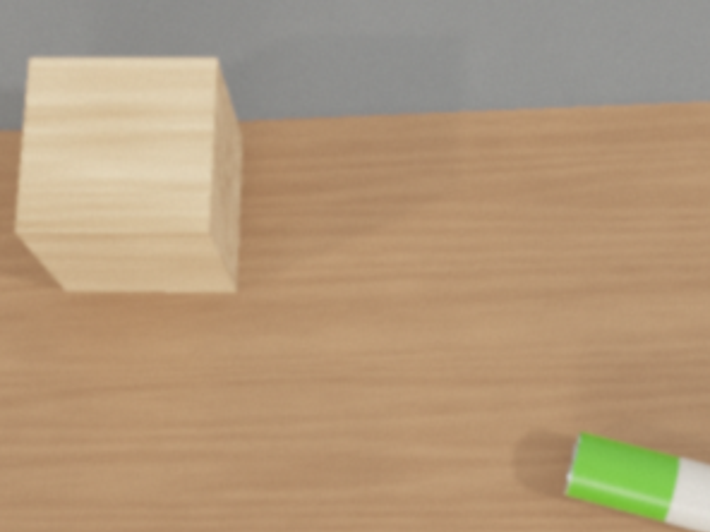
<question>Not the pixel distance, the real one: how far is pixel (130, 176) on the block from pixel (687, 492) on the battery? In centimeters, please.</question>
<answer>13.5 cm.</answer>
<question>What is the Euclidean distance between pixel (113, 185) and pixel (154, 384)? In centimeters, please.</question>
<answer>5.7 cm.</answer>
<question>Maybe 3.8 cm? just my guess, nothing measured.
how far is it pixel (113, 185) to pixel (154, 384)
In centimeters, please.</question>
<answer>5.7 cm.</answer>
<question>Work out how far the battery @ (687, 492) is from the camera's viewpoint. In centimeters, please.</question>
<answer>32.7 cm.</answer>
